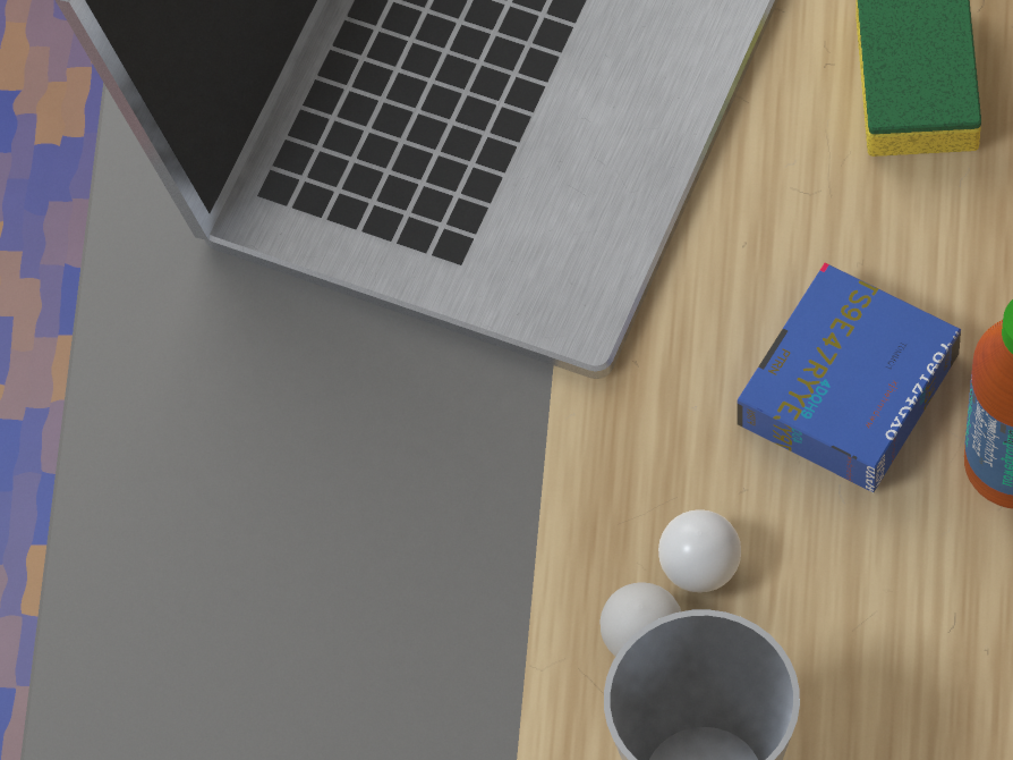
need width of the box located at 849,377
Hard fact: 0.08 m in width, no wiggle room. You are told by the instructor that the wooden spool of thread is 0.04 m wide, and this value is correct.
0.08 m
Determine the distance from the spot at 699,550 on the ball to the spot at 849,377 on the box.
0.12 m
